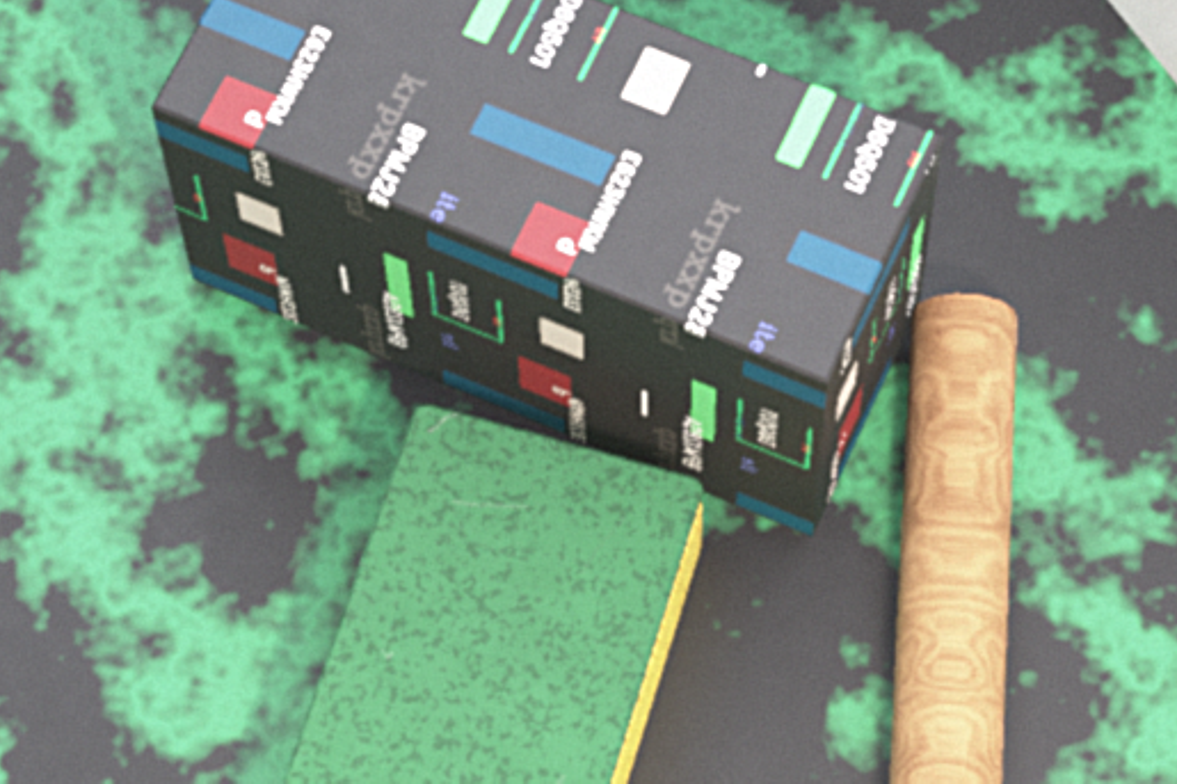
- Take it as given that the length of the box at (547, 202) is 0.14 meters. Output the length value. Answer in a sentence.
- Along its longest axis, the box at (547, 202) measures 0.14 meters.
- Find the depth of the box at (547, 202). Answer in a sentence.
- Relative to the camera, the box at (547, 202) sits at a depth of 0.685 meters.
